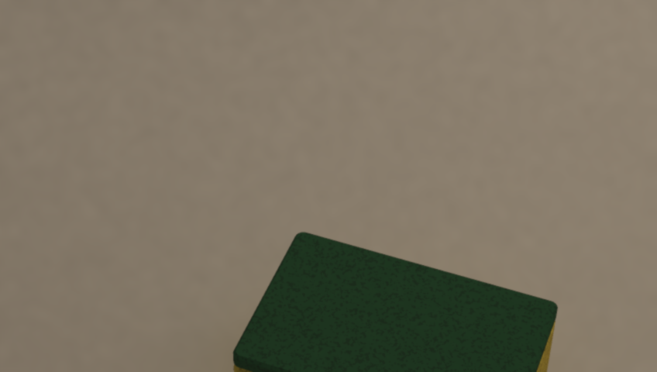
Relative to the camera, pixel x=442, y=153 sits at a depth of 0.643m.
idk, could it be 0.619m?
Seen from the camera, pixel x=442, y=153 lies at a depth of 0.643m.
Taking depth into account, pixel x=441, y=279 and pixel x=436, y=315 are 0.016m apart.
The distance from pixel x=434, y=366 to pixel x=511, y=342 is 0.028m.
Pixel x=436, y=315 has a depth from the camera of 0.533m.
